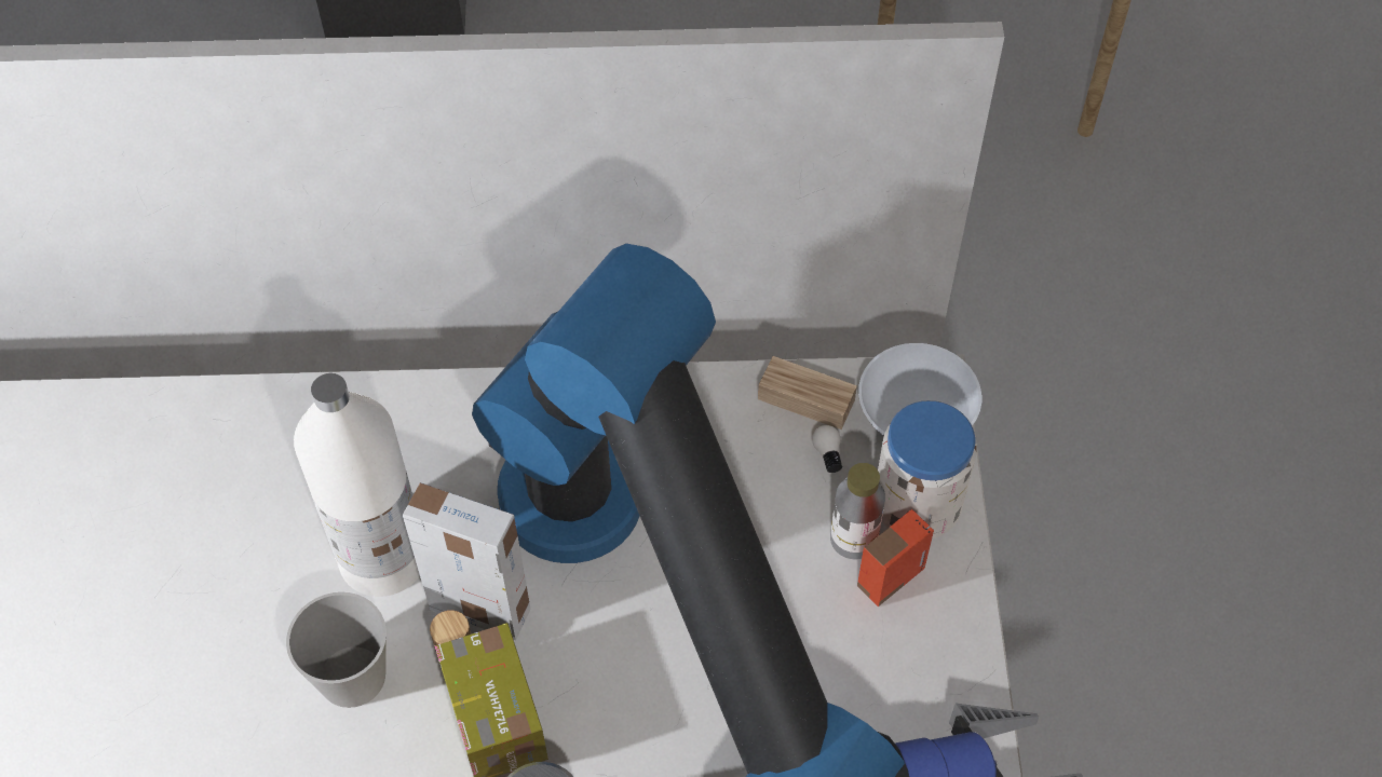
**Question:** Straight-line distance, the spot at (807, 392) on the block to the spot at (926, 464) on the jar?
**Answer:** About 0.21 m.

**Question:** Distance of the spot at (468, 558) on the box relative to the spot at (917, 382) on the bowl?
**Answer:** About 0.54 m.

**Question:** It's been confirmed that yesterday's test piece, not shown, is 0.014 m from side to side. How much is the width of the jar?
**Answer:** About 0.09 m.

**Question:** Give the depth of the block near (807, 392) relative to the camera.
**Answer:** About 1.83 m.

